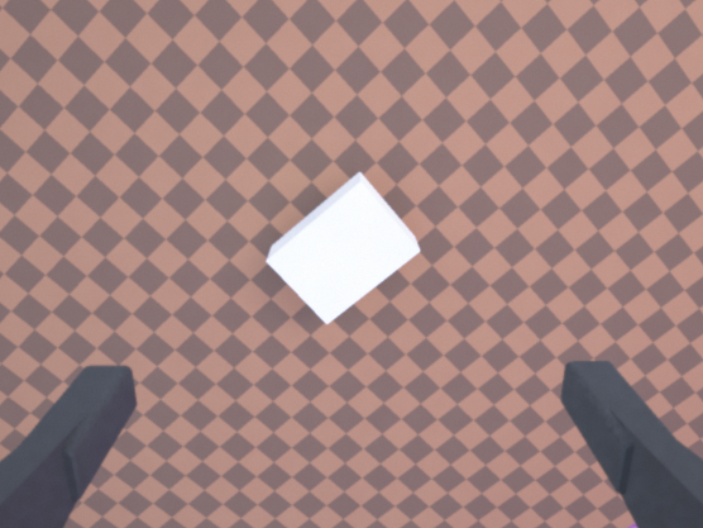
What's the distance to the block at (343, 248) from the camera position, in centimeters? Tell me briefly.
It's 28.9 centimetres away.
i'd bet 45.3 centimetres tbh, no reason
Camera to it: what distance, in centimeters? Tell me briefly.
It's 28.9 centimetres away.
